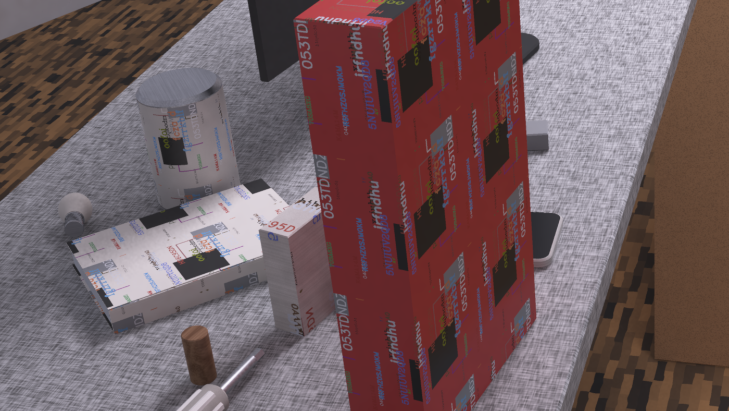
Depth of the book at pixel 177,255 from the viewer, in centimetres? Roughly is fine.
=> 102
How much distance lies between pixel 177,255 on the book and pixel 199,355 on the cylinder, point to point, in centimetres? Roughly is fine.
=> 15
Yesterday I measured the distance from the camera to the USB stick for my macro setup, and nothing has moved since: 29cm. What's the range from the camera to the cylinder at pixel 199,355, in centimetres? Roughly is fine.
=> 89
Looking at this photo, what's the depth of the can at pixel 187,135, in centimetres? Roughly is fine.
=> 108
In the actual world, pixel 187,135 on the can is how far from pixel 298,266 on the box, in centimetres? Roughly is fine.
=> 22
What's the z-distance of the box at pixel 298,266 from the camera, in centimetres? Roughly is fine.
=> 91
